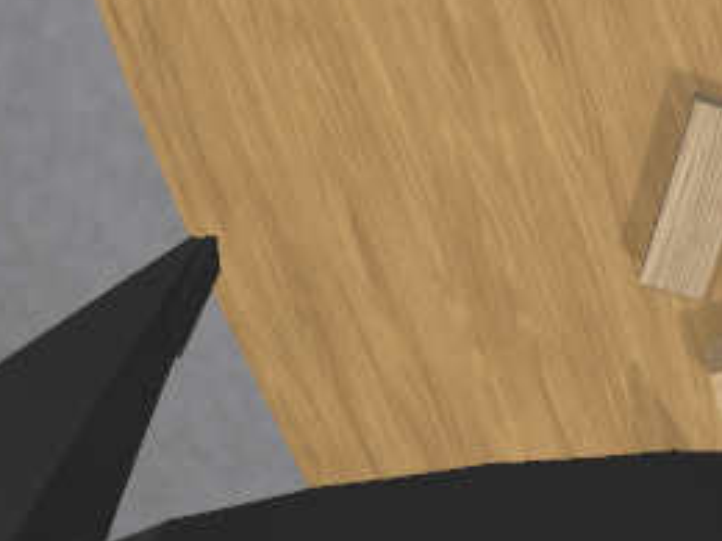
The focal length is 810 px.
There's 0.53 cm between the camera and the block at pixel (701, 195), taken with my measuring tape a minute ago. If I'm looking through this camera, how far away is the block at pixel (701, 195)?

I think there's been a mix-up: it looks like 34.5 cm, not 0.53 cm.

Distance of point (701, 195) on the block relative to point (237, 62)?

25.3 cm

